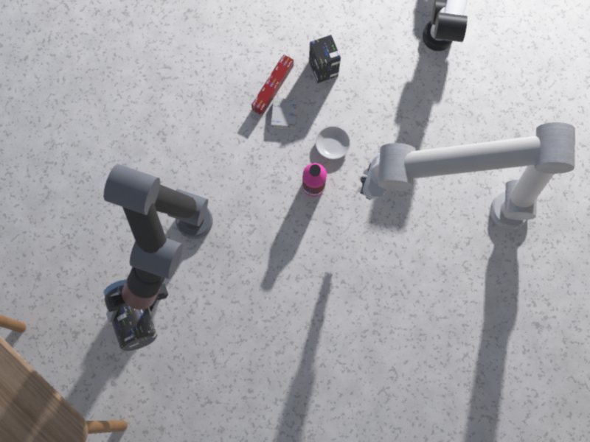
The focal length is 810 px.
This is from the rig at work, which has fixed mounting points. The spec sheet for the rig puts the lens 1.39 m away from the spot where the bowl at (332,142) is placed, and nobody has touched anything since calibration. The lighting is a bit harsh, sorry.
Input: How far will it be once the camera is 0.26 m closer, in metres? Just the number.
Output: 1.13
